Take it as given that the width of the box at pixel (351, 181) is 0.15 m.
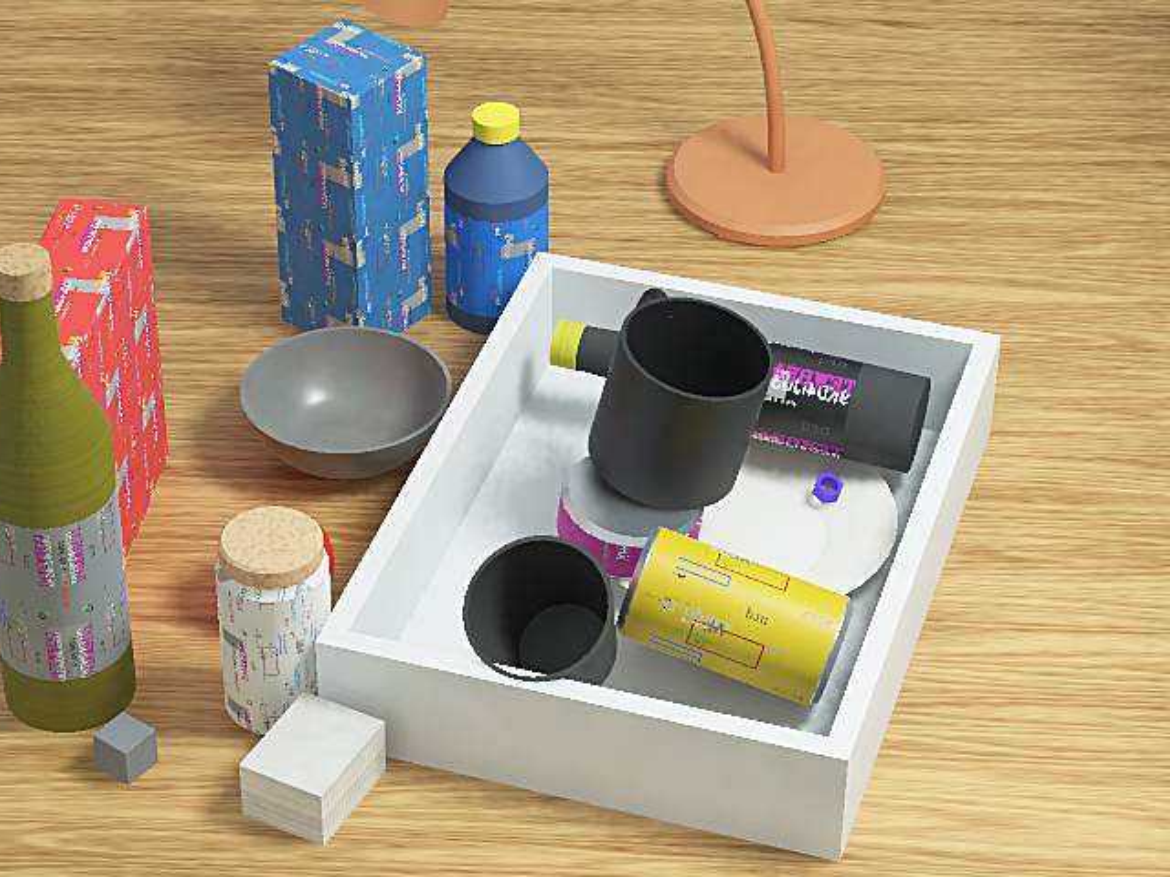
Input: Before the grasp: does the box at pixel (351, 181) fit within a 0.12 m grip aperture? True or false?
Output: false
